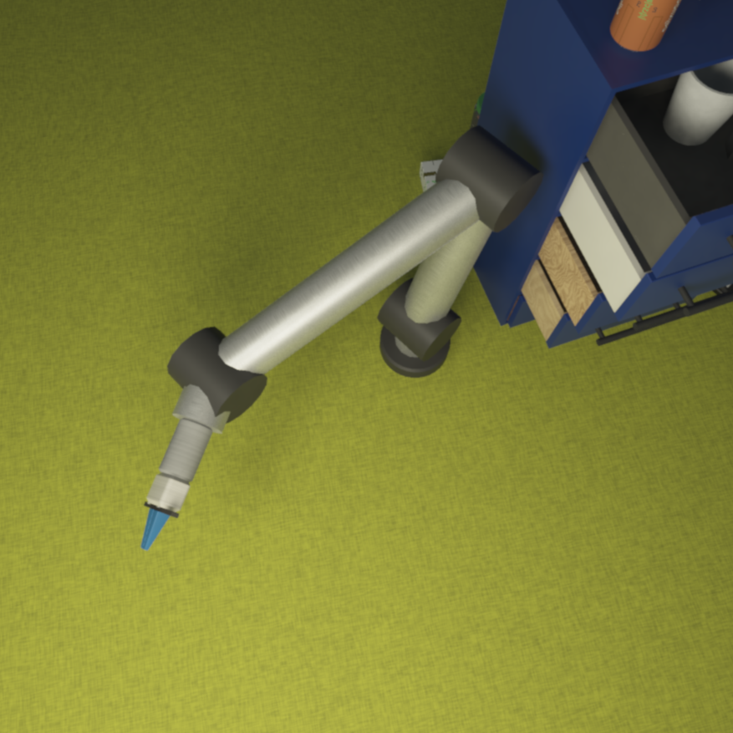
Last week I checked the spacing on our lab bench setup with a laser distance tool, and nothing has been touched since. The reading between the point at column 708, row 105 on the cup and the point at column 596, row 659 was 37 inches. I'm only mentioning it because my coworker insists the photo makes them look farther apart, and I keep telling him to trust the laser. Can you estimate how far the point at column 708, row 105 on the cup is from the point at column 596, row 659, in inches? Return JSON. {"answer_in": 37}
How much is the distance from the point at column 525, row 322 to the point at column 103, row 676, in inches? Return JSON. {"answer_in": 41.4}
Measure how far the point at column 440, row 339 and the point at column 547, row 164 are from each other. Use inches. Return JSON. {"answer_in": 15.5}
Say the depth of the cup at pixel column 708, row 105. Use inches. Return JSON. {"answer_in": 35.3}
